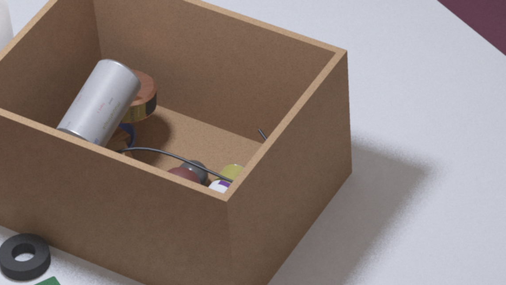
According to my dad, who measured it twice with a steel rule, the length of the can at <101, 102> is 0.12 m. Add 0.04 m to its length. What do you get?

0.16 m

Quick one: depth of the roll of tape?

about 2.85 m

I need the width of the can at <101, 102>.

about 0.07 m

